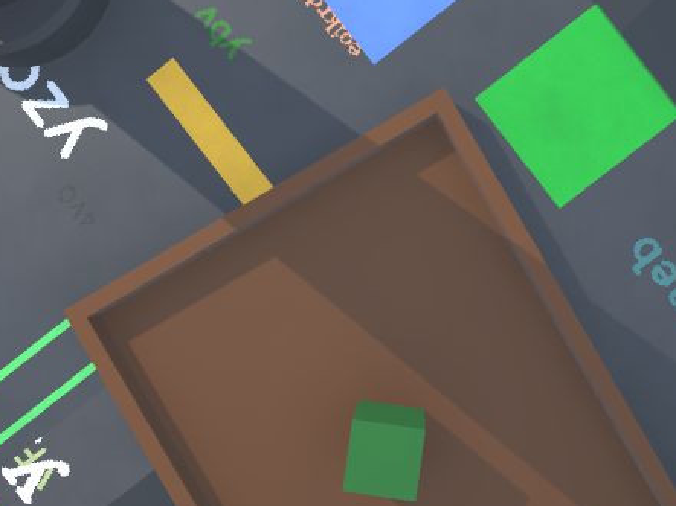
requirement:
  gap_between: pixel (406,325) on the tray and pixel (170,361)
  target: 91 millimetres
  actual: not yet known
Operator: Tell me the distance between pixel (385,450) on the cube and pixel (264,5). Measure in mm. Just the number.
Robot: 195
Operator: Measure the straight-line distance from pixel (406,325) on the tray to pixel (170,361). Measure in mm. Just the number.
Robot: 105
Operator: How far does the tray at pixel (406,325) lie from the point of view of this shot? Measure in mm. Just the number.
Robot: 251
